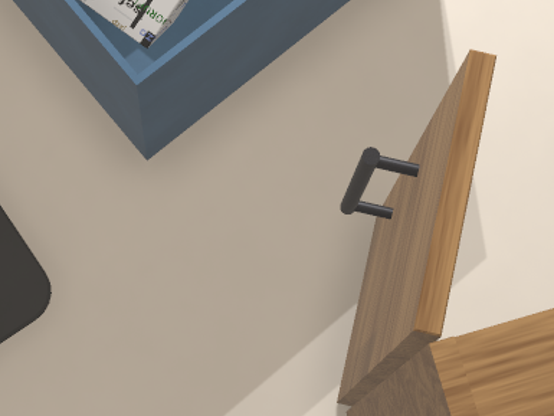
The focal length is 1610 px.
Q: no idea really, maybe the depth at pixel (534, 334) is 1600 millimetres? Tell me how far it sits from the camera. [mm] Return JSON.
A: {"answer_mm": 789}
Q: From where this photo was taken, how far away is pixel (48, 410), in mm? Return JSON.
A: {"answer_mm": 1223}
